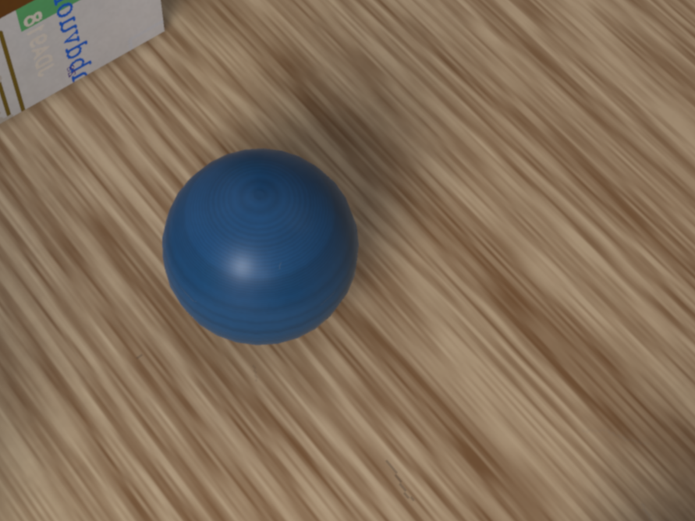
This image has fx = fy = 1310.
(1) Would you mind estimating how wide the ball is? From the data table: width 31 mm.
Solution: Width-wise, the ball comes in at 31 mm.
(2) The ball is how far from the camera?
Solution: Seen from the camera, the ball lies at a depth of 199 mm.
